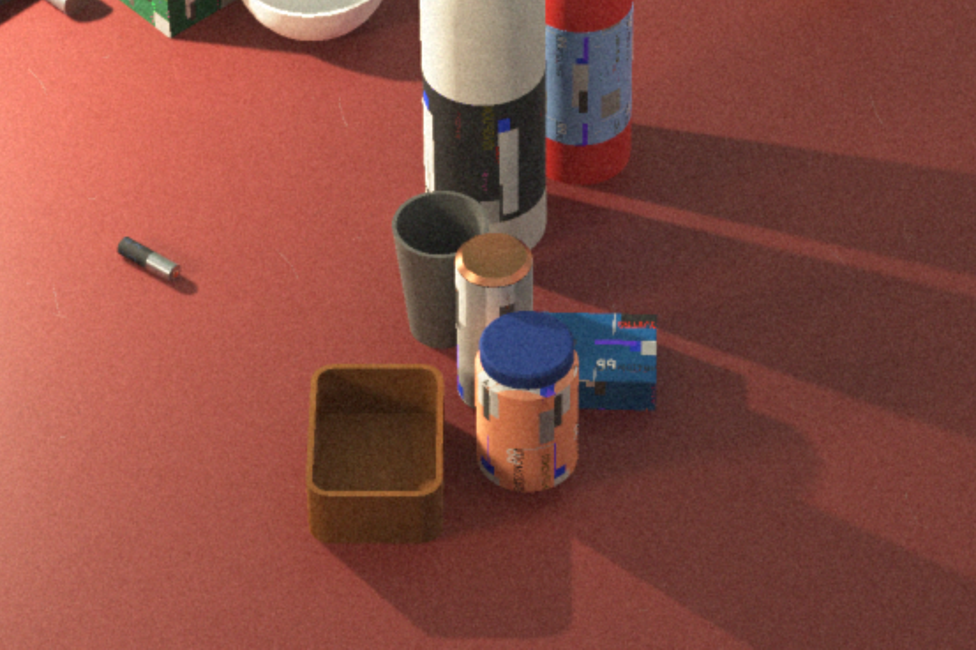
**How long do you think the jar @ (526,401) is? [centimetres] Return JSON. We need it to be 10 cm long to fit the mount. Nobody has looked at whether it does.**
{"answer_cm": 13}

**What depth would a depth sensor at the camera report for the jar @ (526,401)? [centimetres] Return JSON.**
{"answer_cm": 282}

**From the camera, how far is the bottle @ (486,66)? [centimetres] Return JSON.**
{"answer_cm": 292}

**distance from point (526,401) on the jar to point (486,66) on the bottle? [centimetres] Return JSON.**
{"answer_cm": 25}

